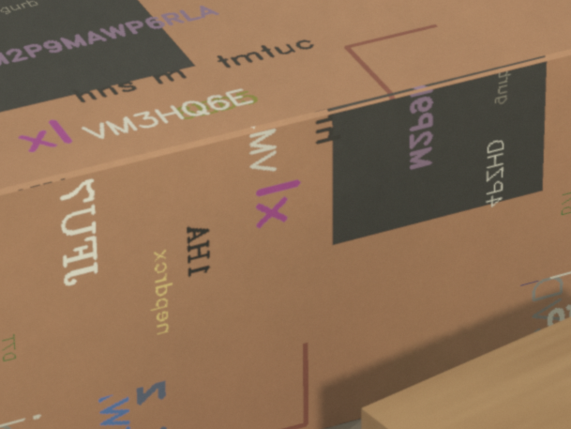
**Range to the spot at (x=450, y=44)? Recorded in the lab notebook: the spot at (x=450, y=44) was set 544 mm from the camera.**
It's 544 mm away.

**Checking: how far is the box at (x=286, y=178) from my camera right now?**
The camera is 531 mm from the box at (x=286, y=178).

